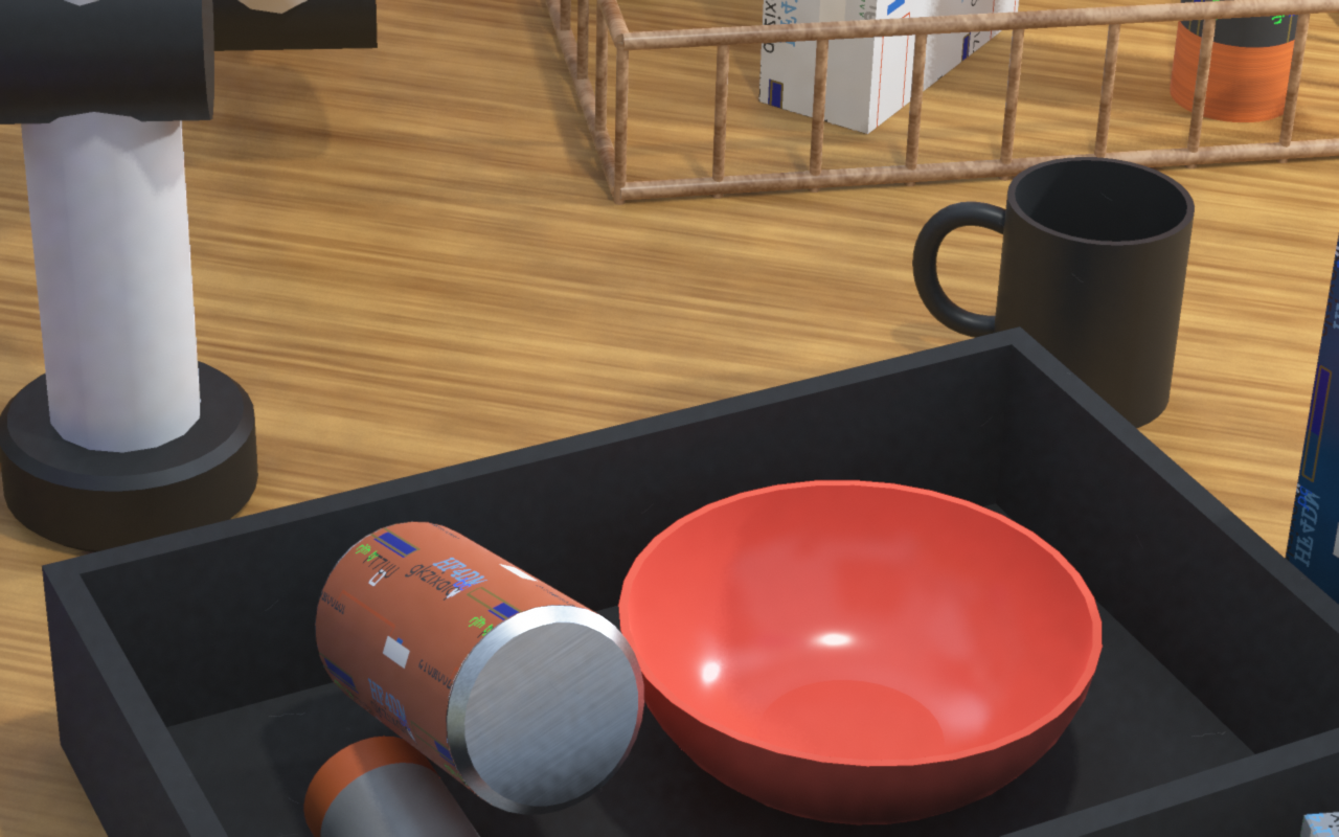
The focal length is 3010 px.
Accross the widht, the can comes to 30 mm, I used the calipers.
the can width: 30 mm
